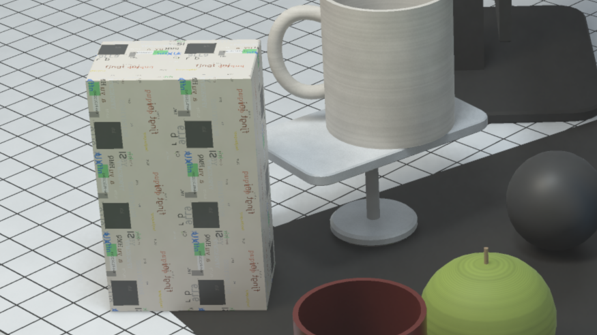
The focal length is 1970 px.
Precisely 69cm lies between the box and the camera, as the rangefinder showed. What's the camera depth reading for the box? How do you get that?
Depth: about 69.0 cm (your figure)
Answer: 69.0 cm
